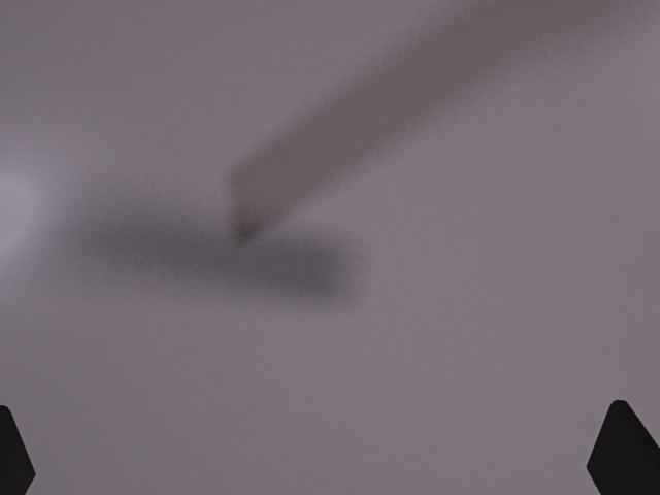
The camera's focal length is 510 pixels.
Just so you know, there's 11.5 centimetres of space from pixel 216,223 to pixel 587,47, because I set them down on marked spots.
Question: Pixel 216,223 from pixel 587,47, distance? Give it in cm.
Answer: 11.5 centimetres.

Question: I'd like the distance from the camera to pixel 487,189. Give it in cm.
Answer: Approximately 15.4 centimetres.

